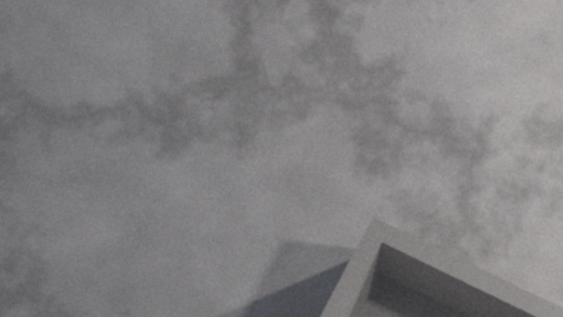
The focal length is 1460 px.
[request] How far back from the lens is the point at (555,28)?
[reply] 1.048 meters
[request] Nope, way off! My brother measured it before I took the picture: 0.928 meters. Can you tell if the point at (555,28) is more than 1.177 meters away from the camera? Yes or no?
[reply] no
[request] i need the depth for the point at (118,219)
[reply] 0.899 meters
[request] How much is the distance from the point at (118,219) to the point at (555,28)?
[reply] 0.301 meters
